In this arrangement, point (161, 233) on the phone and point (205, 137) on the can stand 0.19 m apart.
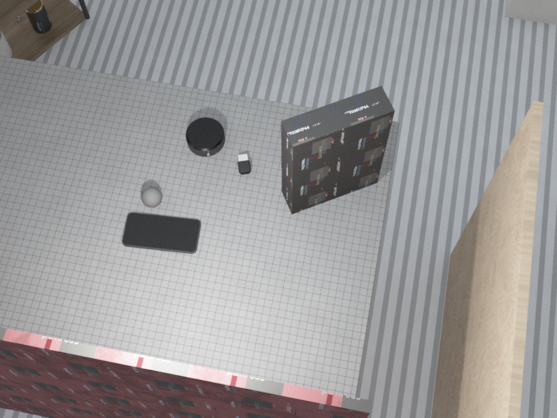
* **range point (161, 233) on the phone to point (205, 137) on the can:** 0.19 m
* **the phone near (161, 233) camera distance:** 1.37 m
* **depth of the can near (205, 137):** 1.42 m
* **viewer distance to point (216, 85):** 2.22 m
